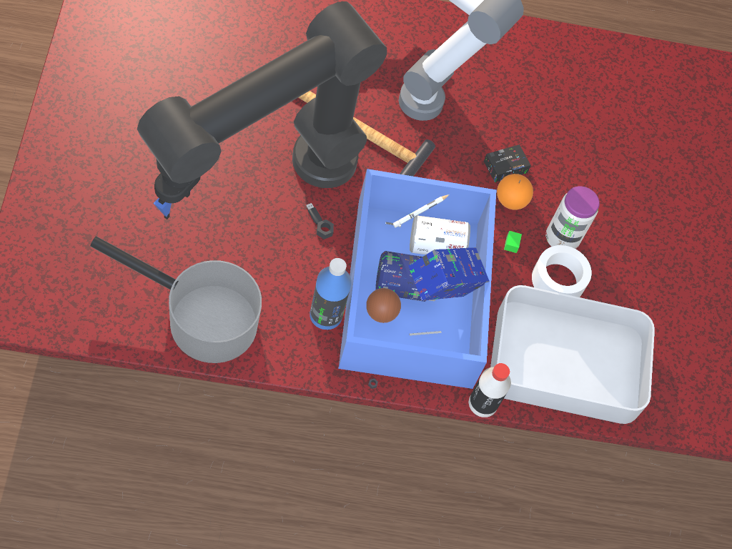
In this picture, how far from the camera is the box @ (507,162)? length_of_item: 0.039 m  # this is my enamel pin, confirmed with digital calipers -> 2.59 m
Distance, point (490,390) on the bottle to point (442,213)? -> 0.44 m
